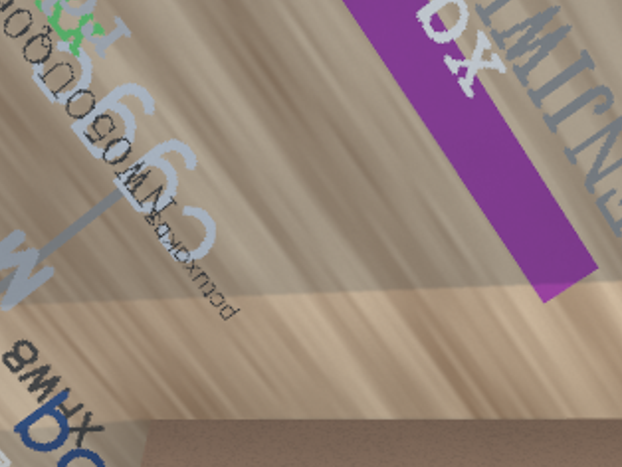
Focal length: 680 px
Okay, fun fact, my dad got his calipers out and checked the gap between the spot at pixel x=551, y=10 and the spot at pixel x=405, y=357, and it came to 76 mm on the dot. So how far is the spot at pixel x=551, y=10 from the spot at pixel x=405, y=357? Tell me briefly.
Straight-line distance, the spot at pixel x=551, y=10 to the spot at pixel x=405, y=357: 76 mm.
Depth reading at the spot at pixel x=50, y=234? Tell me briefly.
The camera is separated from the spot at pixel x=50, y=234 by 143 mm.
